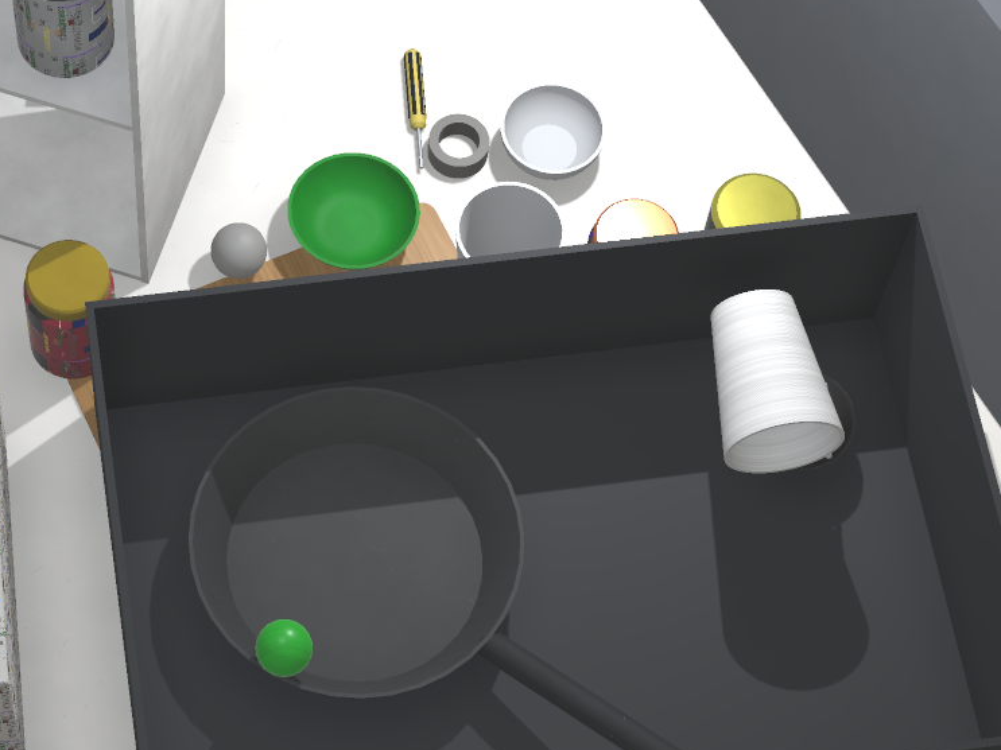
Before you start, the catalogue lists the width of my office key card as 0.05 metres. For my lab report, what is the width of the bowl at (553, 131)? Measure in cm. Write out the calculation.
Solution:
Distance from the camera ≈ 238.6 cm
Edges: (501, 131), (605, 131)
Span in the image = 605 - 501 = 104 px
Focal length ≈ 3070 px
Real span = distance from the camera · span in the image / focal length = 238.6 · 104 / 3070 = 8.1 cm
